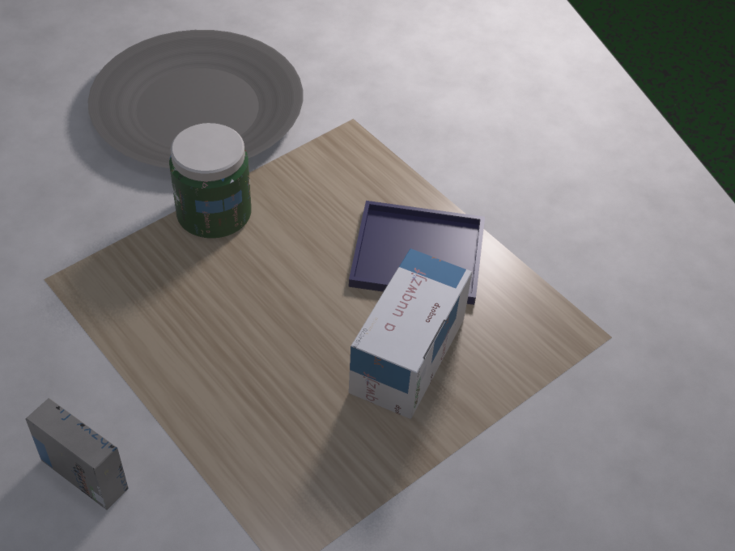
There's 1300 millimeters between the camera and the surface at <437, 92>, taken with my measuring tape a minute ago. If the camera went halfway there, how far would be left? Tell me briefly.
Going by the figure you gave, it's 650 millimeters.
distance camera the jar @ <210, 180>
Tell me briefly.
The depth of the jar @ <210, 180> is 1062 millimeters.
